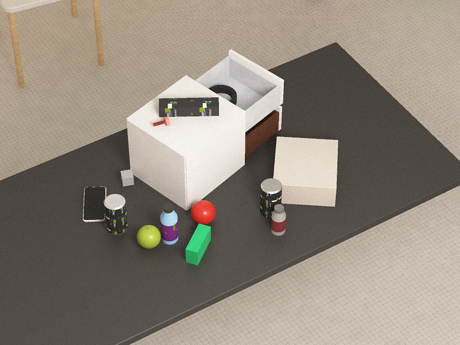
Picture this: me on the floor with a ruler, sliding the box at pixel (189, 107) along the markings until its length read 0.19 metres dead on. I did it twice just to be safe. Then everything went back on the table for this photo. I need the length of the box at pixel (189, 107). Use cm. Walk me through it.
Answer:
Physical span ~ 19.0 cm (given)
Answer: 19.0 cm
